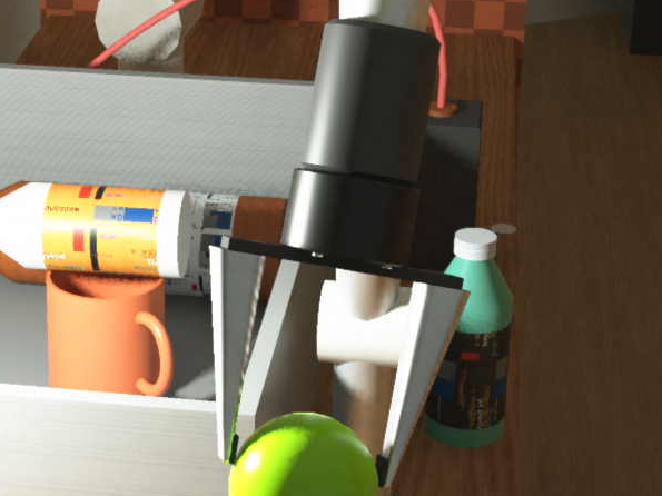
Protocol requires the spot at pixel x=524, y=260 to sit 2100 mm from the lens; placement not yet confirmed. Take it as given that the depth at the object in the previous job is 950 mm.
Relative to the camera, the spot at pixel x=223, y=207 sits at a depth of 1651 mm.
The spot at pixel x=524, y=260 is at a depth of 3640 mm.
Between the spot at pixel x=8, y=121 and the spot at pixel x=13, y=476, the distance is 608 mm.
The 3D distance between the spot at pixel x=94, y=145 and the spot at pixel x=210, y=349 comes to 247 mm.
